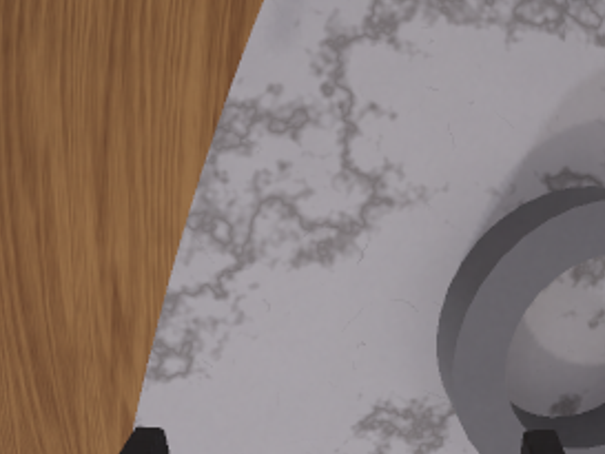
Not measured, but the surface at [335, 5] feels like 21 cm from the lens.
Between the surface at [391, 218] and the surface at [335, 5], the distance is 7.2 cm.
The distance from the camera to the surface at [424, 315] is 20.5 cm.
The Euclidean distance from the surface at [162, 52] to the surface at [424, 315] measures 12.6 cm.
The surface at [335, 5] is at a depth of 18.2 cm.
